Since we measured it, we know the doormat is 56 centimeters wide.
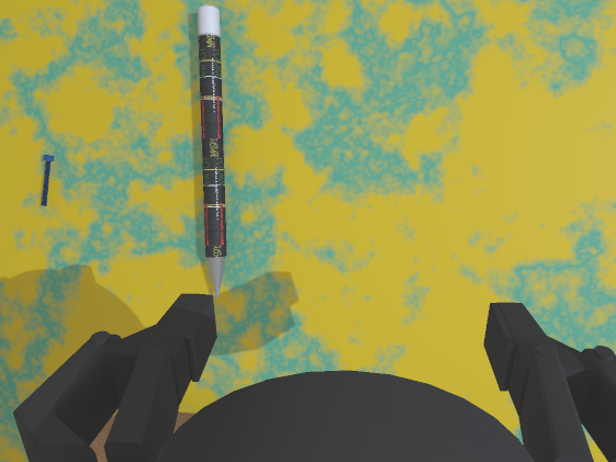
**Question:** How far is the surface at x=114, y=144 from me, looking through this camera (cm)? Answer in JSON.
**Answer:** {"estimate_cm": 27.7}

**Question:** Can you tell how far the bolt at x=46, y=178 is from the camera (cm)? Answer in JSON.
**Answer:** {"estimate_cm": 28.2}

